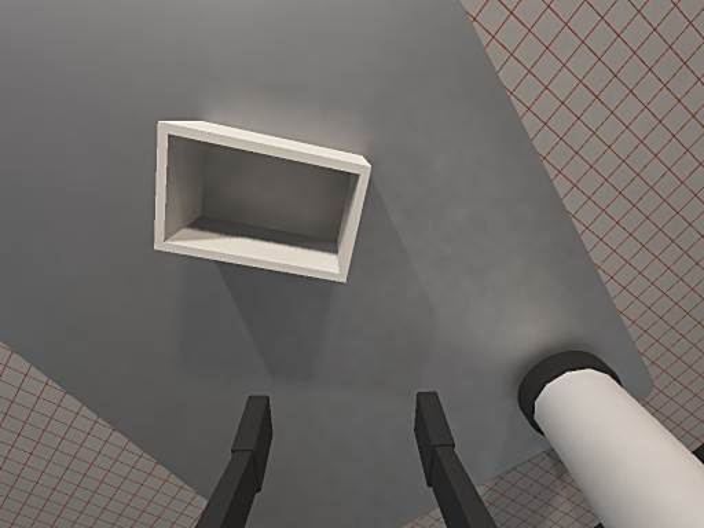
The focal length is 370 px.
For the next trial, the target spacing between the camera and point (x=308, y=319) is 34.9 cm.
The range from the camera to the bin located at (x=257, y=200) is 27.9 cm.
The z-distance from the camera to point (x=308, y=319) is 32.1 cm.
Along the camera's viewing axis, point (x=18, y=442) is 35.4 cm out.
